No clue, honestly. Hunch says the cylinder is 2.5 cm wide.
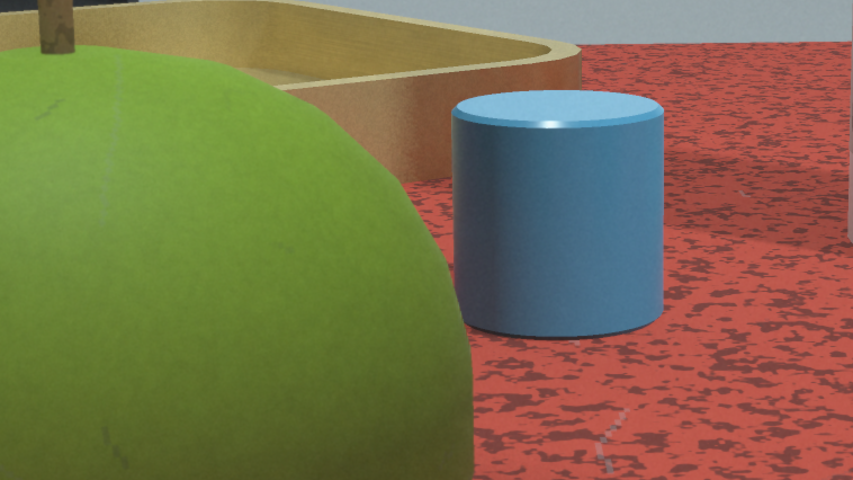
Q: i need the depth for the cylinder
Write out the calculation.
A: Physical size: about 3.0 cm
Edges: (452, 215), (663, 215)
Apparent size = 663 - 452 = 211 px
Focal length: about 2050 px
Depth = focal length * physical size / apparent size = 2050 * 3.0 / 211 = 29.1 cm
